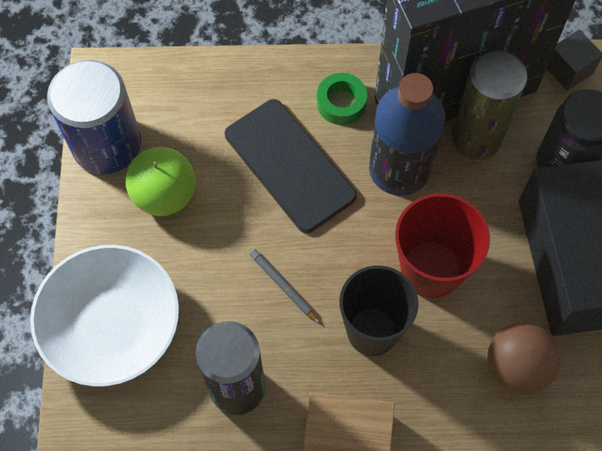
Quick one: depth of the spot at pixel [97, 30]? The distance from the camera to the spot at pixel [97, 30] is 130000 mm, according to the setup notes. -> That 130000 mm doesn't fit this picture. I'd estimate 2171 mm.
